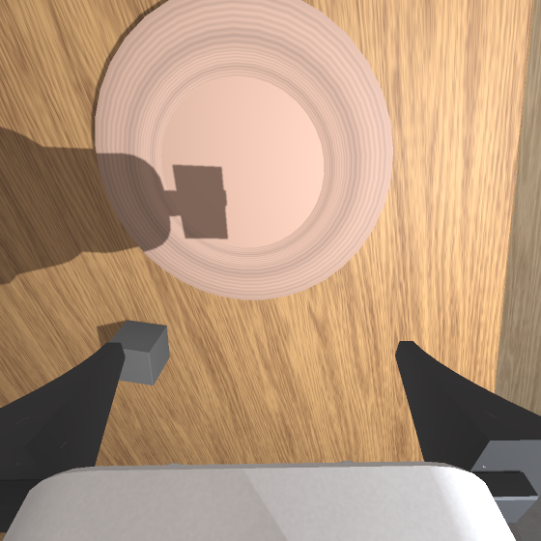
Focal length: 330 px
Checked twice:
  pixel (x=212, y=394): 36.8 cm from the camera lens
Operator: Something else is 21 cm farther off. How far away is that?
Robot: 57.8 cm
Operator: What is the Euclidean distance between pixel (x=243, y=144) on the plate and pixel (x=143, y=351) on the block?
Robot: ~19.6 cm
